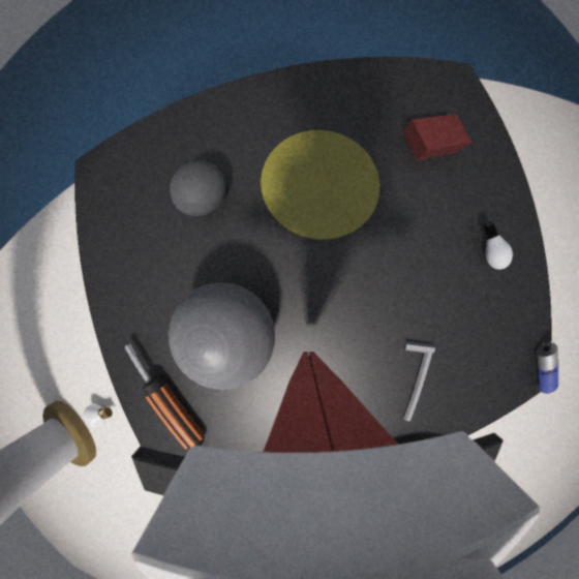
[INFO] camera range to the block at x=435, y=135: 6 in
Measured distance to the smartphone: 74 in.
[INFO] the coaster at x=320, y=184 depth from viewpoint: 7 in
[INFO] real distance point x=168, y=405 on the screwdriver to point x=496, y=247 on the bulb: 11 in
